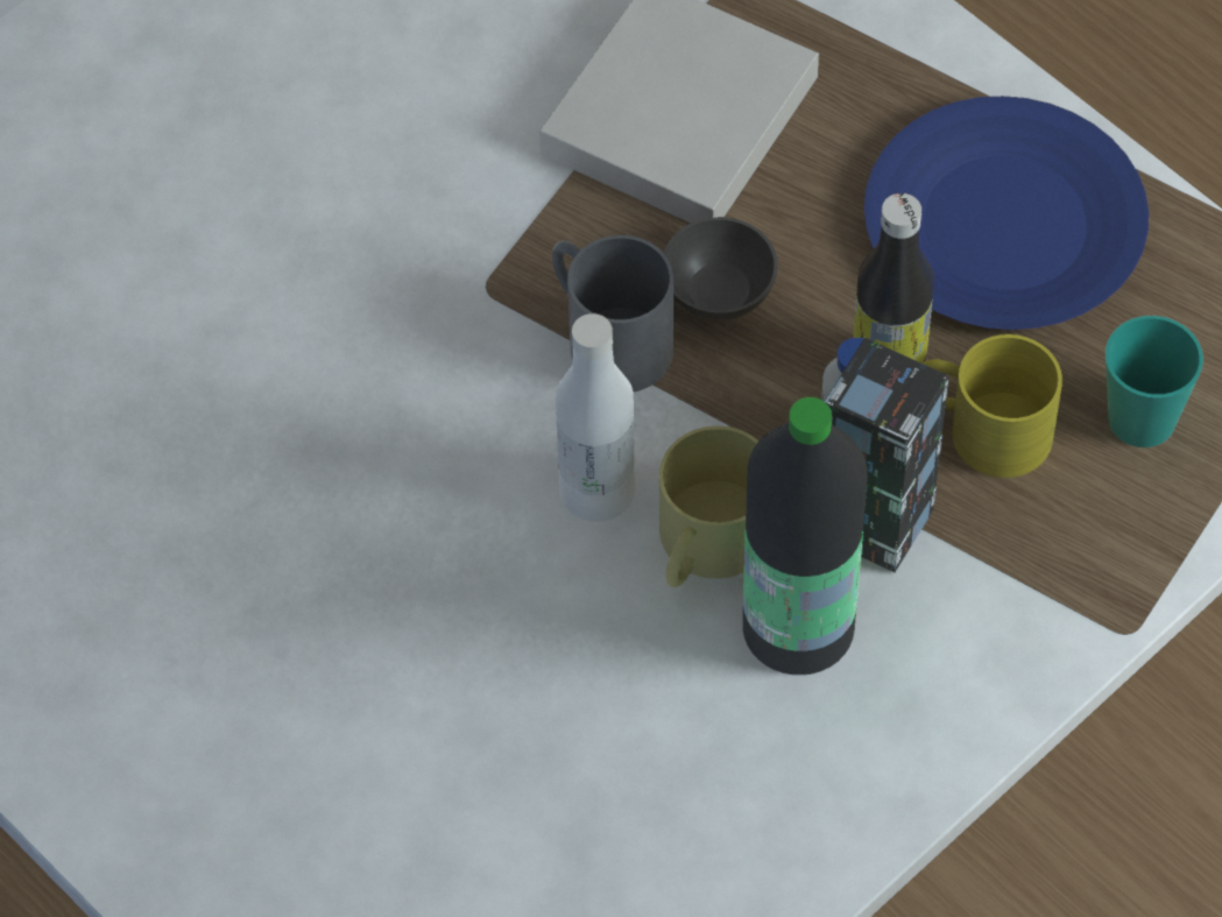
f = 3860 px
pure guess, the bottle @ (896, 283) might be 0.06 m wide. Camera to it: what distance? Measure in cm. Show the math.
Actual size ≈ 5.9 cm
Edge pixels: (857, 273), (933, 280)
Size in pixels = √((933 - 857)² + (280 - 273)²) = 76 px
Depth = focal length · actual size / size in pixels = 3860 · 5.9 / 76 = 299.7 cm
